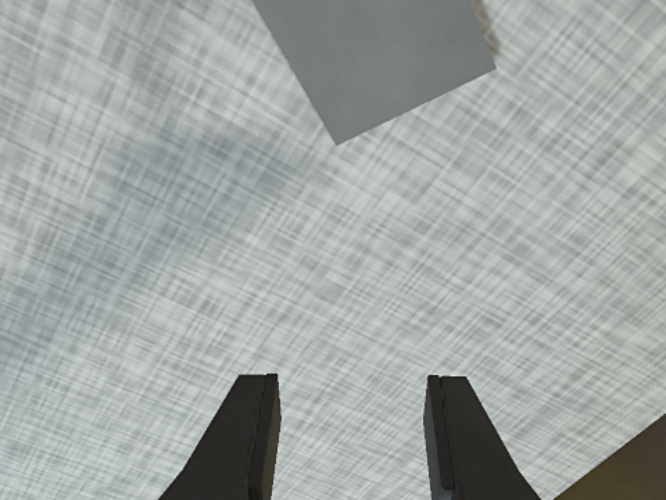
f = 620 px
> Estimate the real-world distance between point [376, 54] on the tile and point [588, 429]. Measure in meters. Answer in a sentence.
Measured point to point, point [376, 54] on the tile and point [588, 429] are 0.353 m apart.
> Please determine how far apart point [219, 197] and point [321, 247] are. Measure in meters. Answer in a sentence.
In the real scene, point [219, 197] and point [321, 247] are separated by 0.071 m, point to point.
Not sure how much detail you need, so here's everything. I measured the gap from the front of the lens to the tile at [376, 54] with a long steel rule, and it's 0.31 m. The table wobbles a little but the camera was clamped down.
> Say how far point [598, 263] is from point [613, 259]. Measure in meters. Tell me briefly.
Straight-line distance, point [598, 263] to point [613, 259]: 0.01 m.
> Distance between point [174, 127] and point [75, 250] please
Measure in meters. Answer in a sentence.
The segment joining point [174, 127] and point [75, 250] has a length of 0.11 m.
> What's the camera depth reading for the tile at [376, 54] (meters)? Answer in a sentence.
The scene depth at the tile at [376, 54] is 0.31 m.
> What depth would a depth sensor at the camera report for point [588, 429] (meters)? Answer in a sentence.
Point [588, 429] has a depth from the camera of 0.473 m.
